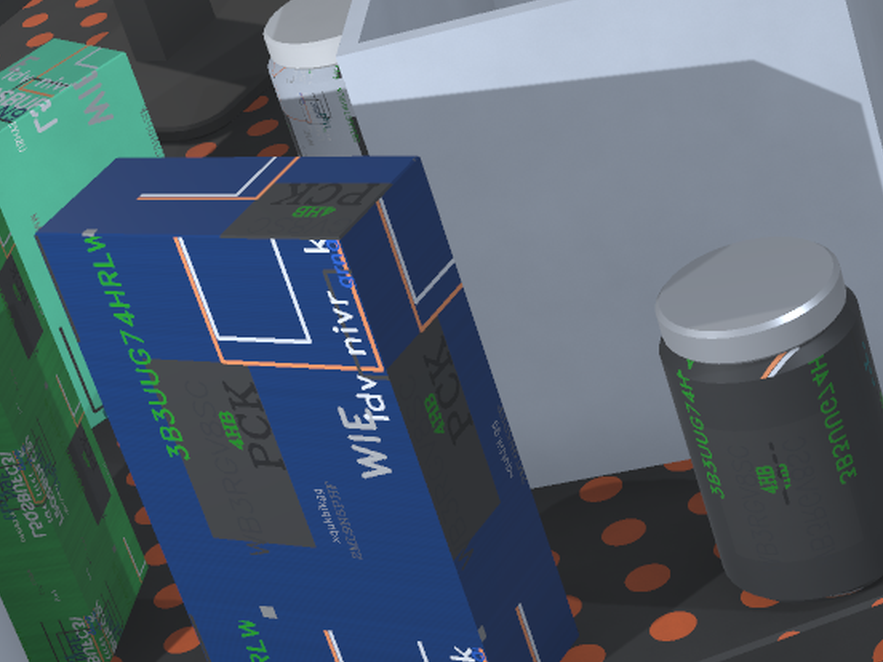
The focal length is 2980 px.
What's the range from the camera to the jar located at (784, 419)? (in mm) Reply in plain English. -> The depth of the jar located at (784, 419) is 1113mm.
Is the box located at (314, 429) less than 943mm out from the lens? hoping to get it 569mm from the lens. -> no
